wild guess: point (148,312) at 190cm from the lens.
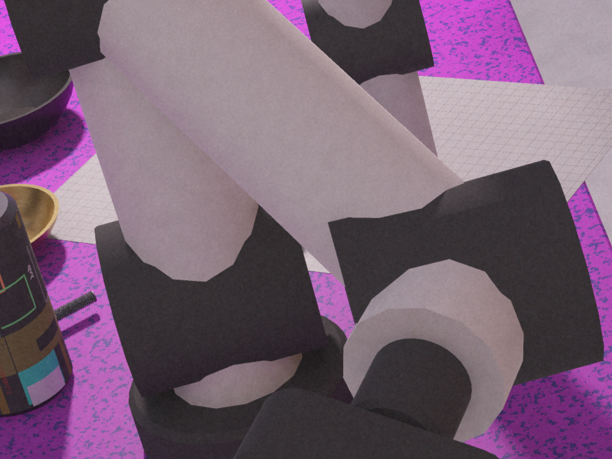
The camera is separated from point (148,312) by 126.5cm.
